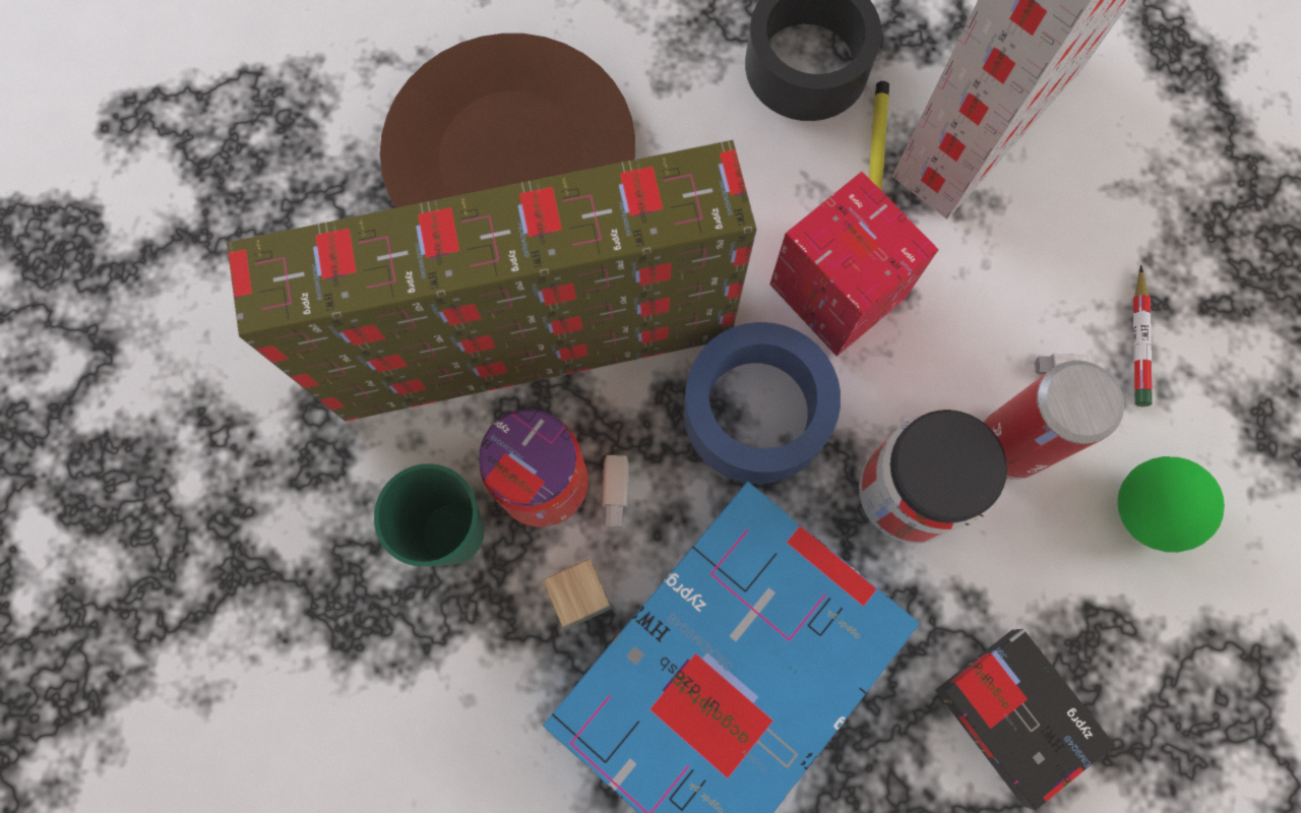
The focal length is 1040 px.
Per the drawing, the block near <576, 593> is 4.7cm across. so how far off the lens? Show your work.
Real size = 4.7 cm (given)
Opposite edges: (553, 604), (601, 583)
Apparent size = √((601 − 553)² + (604 − 583)²) = 52 px
Distance from the camera = focal length × real size ÷ apparent size = 1040 × 4.7 ÷ 52 = 94.0 cm
